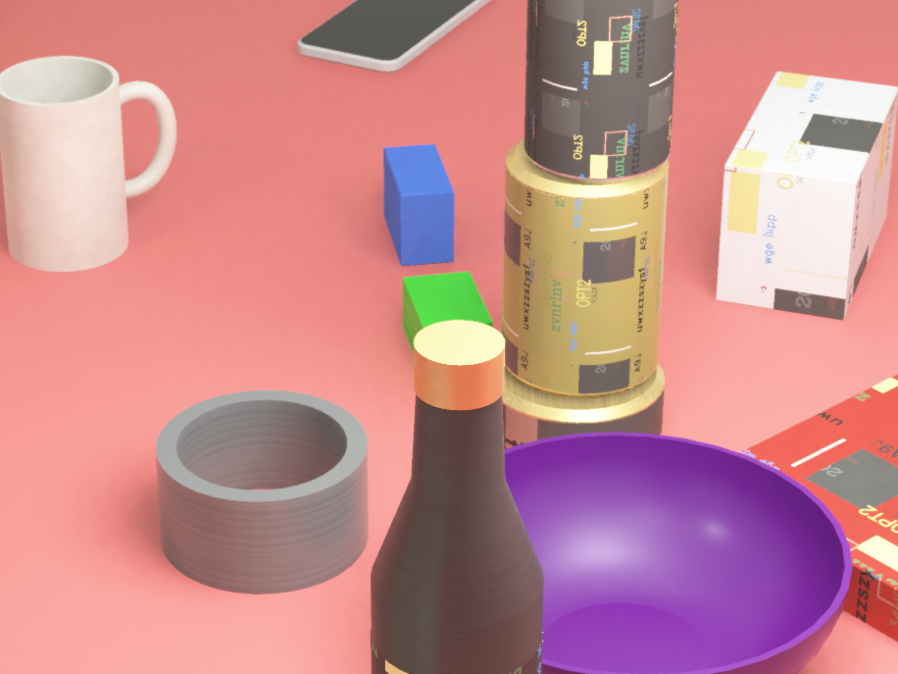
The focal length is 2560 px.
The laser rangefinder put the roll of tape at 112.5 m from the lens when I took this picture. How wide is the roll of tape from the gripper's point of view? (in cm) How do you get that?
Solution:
112.5 m can't be right, so I'll go by the picture.
Depth ≈ 112.5 cm
Edges: (157, 494), (366, 490)
Size in the image = √((366 - 157)² + (494 - 490)²) = 209 px
Physical size = depth × size in the image / focal length = 112.5 × 209 / 2560 = 9.2 cm
